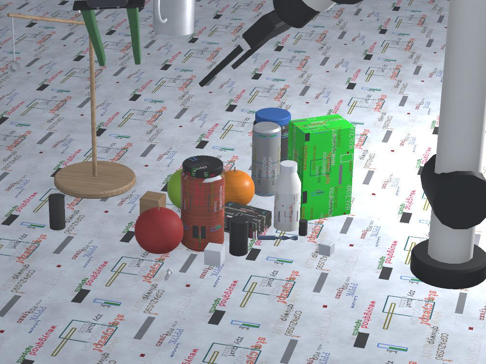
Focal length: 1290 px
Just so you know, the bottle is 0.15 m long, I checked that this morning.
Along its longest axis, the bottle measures 0.15 m.
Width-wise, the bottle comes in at 0.05 m.
